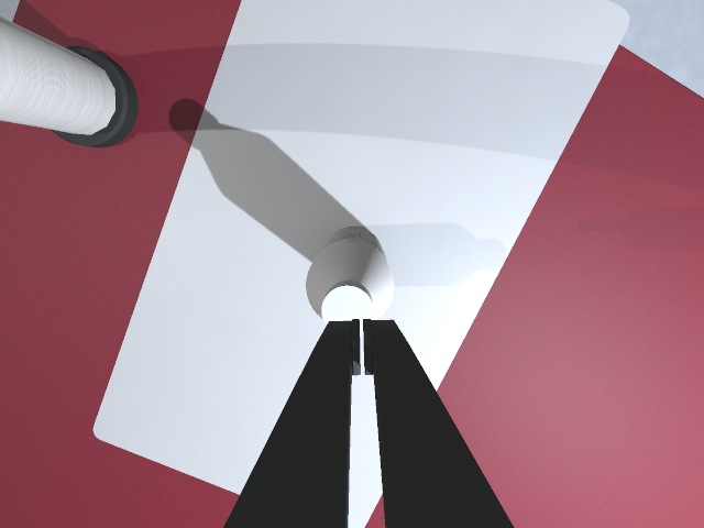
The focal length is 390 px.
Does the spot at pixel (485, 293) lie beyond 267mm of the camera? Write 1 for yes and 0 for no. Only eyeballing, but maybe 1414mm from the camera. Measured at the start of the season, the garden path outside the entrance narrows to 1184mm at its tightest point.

1.

